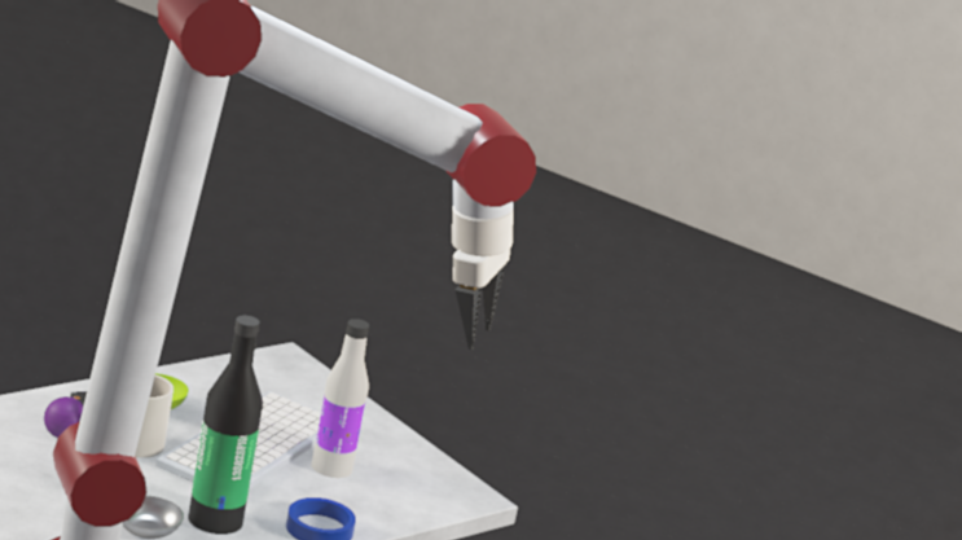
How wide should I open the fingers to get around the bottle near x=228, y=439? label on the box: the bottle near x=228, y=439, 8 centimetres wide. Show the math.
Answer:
Actual size = 8.0 cm (your figure)
There's nothing to calculate: the width is 8.0 cm.
